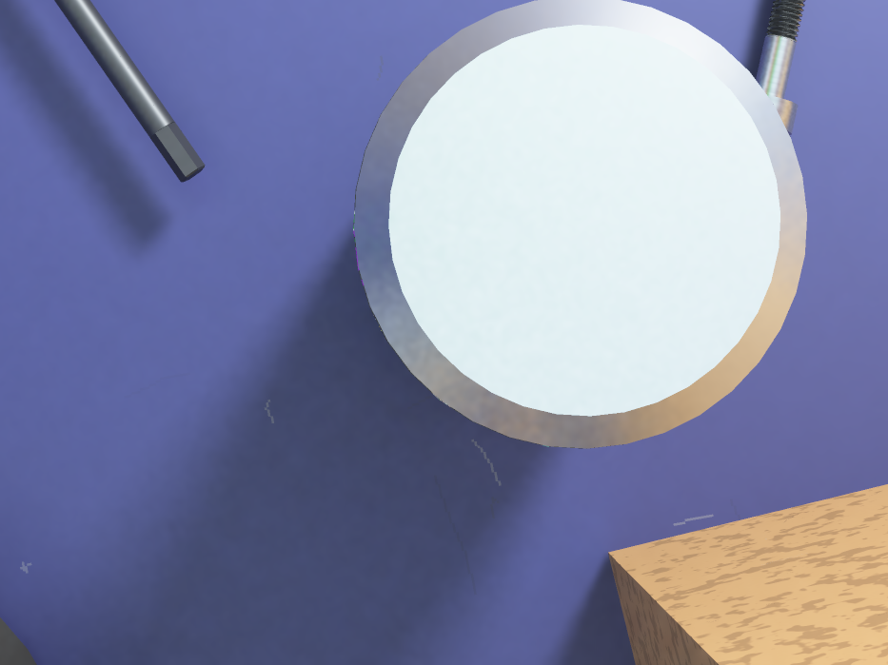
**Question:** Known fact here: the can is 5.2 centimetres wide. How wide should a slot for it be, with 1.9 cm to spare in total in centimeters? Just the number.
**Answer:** 7.1

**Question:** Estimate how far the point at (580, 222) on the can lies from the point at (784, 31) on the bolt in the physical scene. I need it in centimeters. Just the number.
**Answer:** 14.2

